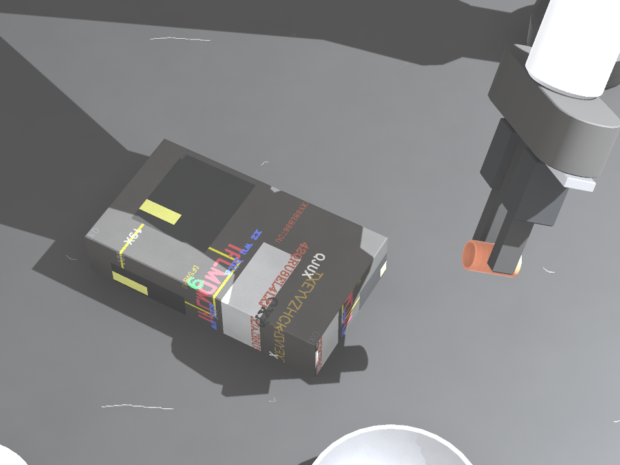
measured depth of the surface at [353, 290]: 1022 millimeters
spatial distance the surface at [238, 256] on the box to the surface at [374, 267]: 91 millimeters
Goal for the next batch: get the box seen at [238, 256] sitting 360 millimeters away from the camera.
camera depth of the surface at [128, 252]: 1038 millimeters
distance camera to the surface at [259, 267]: 1030 millimeters
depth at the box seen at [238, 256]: 1036 millimeters
